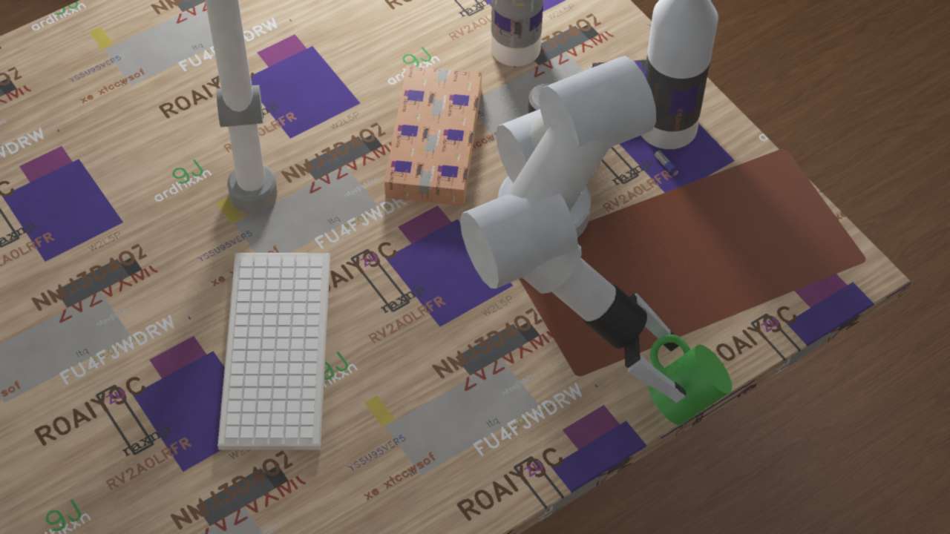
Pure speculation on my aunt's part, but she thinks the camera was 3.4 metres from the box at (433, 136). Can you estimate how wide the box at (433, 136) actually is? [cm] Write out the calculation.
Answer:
Distance from the camera ≈ 242.9 cm
Endpoints: (394, 129), (473, 141)
Apparent span = √((473 − 394)² + (141 − 129)²) = 80 px
Focal length ≈ 1700 px
Actual span = distance from the camera × apparent span / focal length = 242.9 × 80 / 1700 = 11.4 cm
